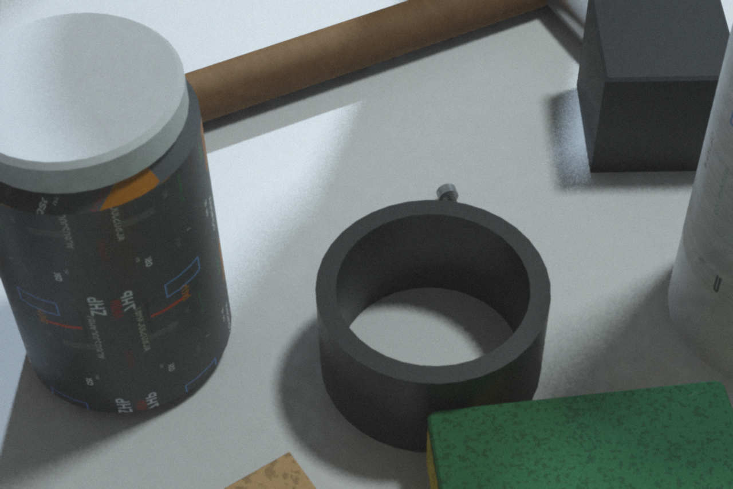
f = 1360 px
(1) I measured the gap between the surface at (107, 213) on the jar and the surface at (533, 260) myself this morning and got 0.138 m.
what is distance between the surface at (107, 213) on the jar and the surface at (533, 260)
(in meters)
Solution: 0.138
